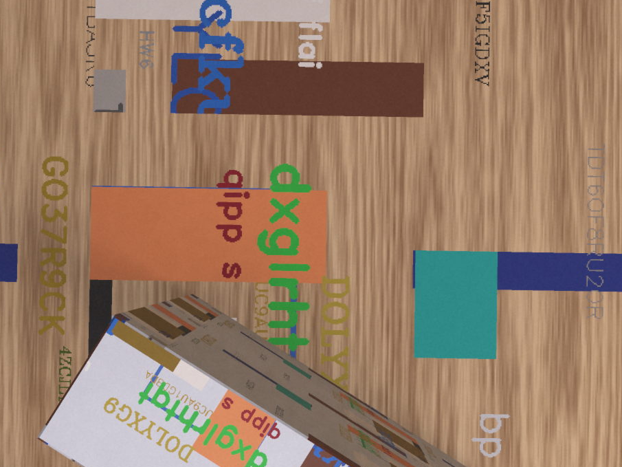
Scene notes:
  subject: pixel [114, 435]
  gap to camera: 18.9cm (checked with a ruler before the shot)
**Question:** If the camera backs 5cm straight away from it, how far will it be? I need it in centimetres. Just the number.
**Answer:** 23.9

